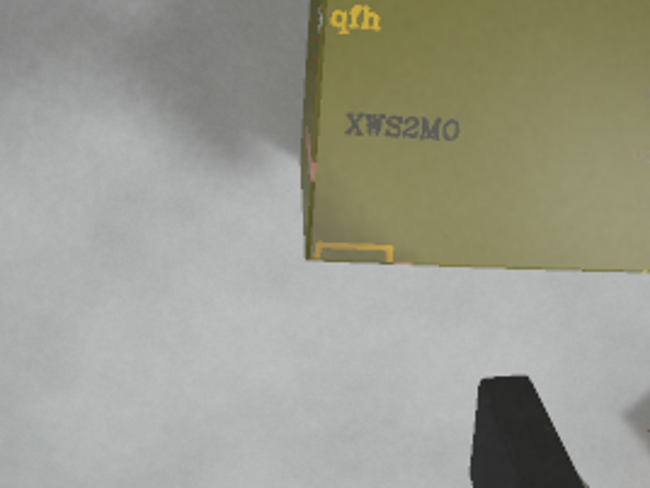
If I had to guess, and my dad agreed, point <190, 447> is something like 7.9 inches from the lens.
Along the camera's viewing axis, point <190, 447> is 8.9 inches out.
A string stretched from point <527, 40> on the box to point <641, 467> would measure 6.8 inches.
